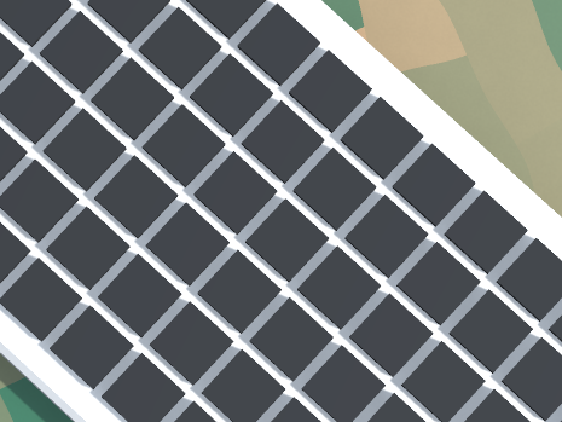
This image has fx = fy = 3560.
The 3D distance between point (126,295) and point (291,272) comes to 4.5 centimeters.
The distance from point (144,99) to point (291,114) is 4 centimeters.
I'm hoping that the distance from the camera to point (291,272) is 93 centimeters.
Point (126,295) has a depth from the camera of 95.8 centimeters.
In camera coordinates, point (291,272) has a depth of 96 centimeters.
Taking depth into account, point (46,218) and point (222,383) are 6.5 centimeters apart.
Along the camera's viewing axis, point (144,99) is 96.6 centimeters out.
